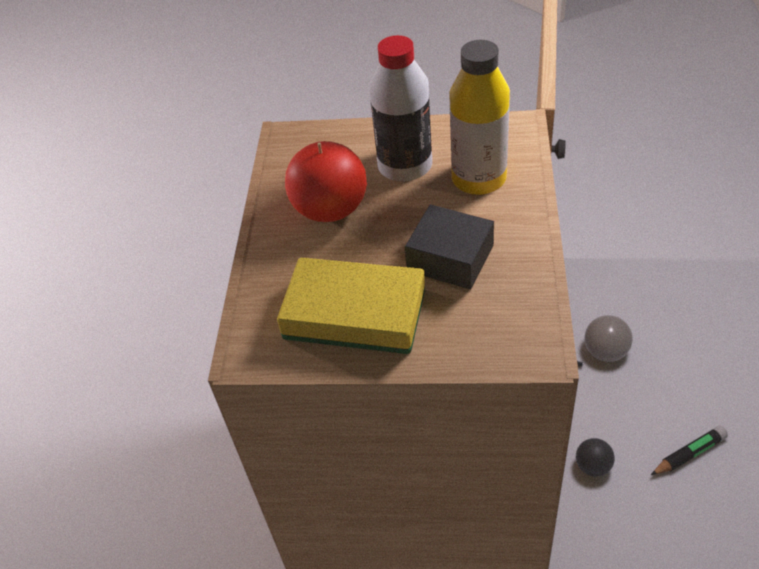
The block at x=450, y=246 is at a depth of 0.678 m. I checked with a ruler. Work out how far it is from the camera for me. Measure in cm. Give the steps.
Distance from the camera = 67.8 cm (given)
Answer: 67.8 cm
